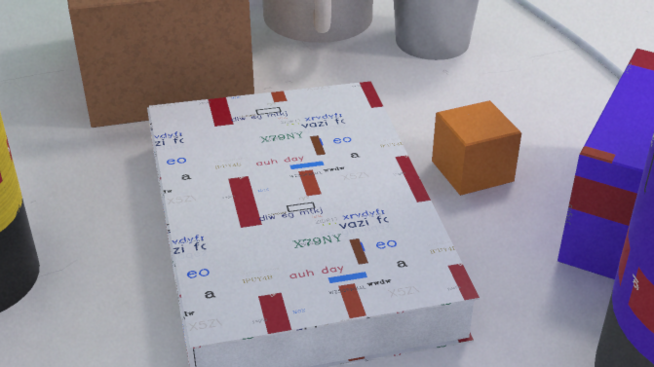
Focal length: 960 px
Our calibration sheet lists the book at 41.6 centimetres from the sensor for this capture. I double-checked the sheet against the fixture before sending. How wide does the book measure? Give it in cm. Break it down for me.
Distance ≈ 41.6 cm (given)
Edge pixels: (169, 249), (433, 206)
Span in the image = sqrt((433 - 169)^2 + (249 - 206)^2) = 267 px
Physical span = distance * span in the image / focal length = 41.6 * 267 / 960 = 11.6 cm
